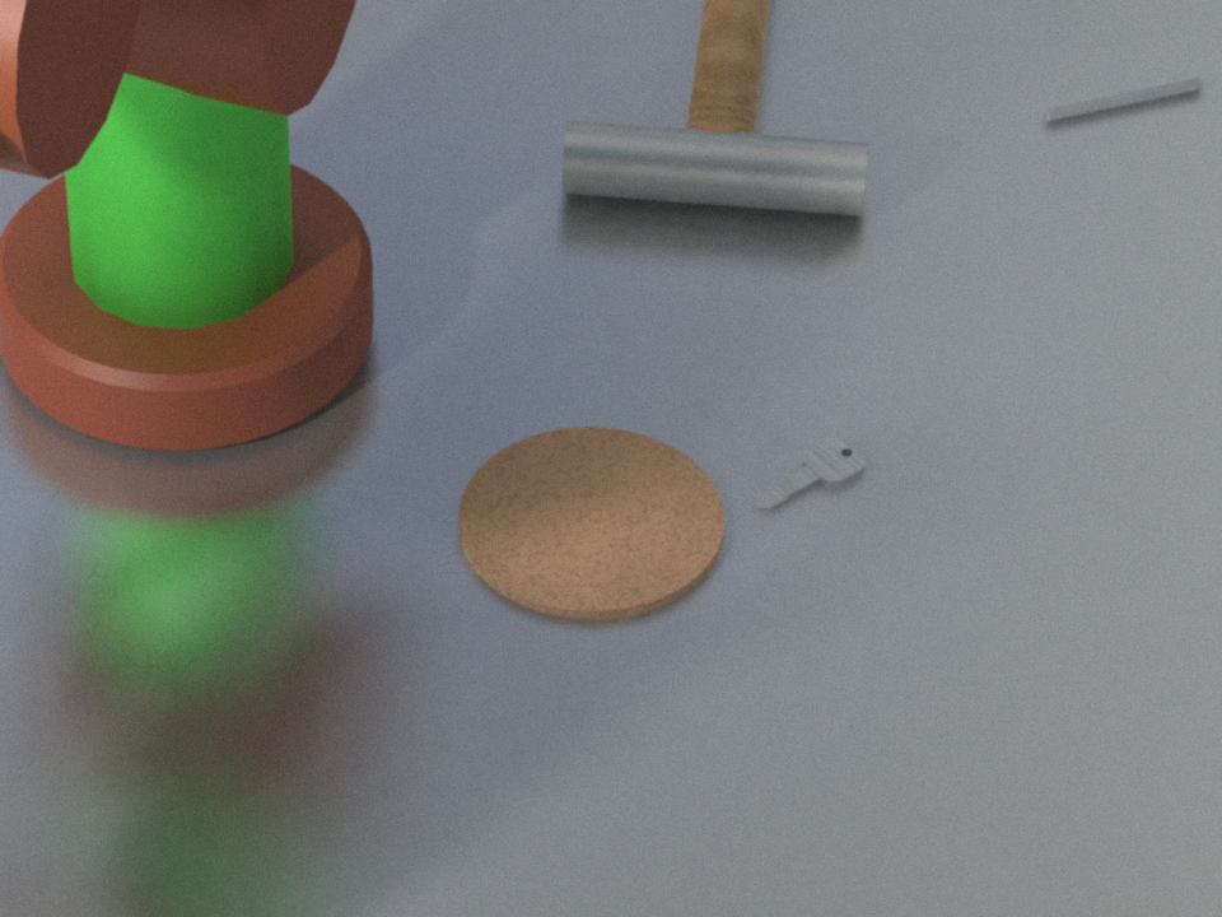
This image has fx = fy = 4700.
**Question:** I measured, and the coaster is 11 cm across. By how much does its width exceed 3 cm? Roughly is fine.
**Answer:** Going by the figure you gave, it's 8 cm.

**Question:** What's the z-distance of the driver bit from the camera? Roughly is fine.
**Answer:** Depth: 217 cm.

